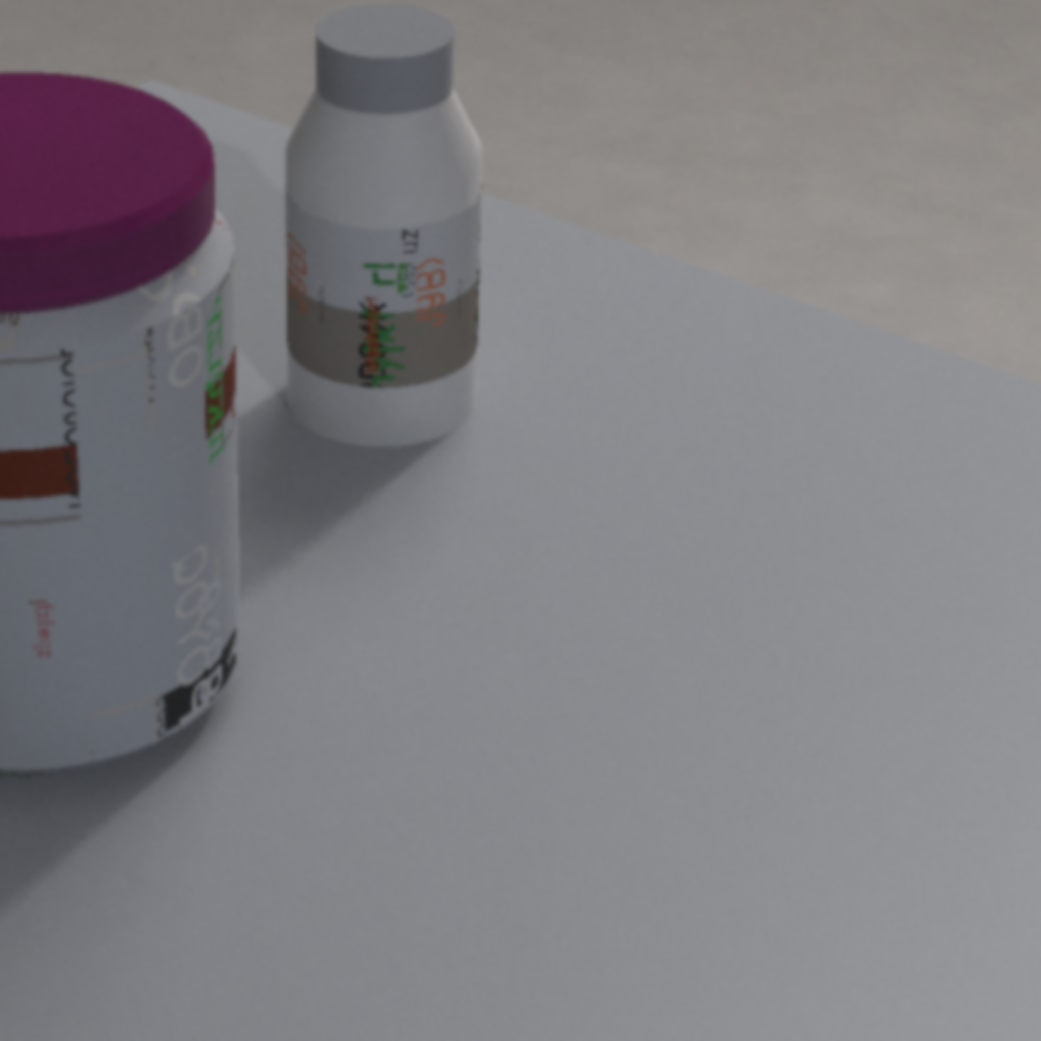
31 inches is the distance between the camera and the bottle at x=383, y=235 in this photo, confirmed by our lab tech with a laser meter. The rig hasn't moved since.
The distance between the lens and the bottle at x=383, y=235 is 31 inches.
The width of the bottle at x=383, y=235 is 2 inches.
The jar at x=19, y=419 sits 25 inches from the camera.
